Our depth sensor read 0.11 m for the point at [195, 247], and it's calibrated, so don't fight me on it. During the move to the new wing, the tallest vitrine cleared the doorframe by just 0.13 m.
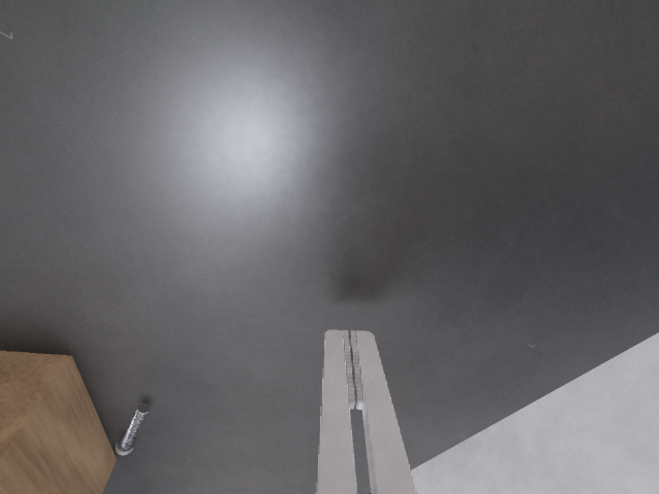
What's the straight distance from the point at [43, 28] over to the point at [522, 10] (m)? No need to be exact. 0.11 m
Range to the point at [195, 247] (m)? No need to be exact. 0.11 m
